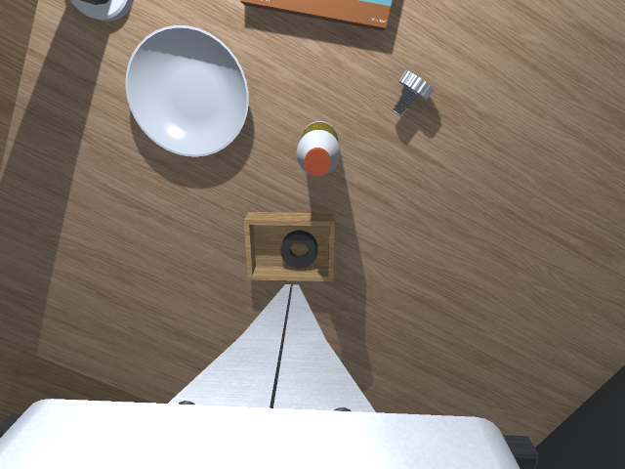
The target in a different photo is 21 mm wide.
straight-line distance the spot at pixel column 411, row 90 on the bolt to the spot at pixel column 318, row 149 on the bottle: 195 mm
